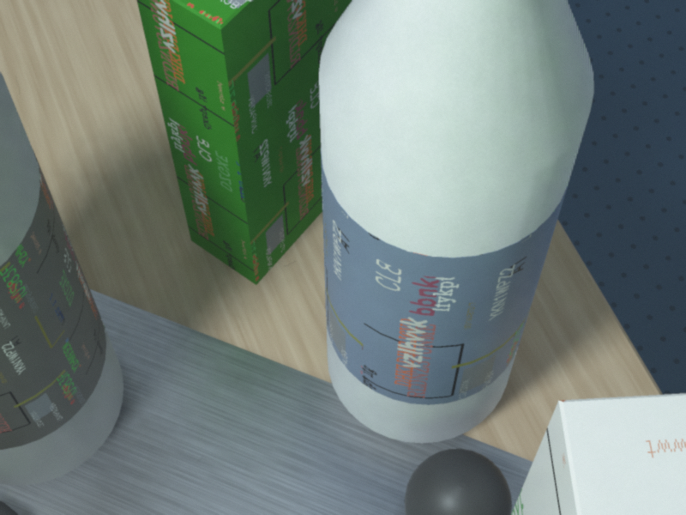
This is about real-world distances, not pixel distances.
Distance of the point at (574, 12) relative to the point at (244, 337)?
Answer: About 983 mm.
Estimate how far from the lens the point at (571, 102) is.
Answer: About 302 mm.
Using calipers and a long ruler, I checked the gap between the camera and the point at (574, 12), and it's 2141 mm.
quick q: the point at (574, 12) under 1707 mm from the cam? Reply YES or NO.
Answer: NO.
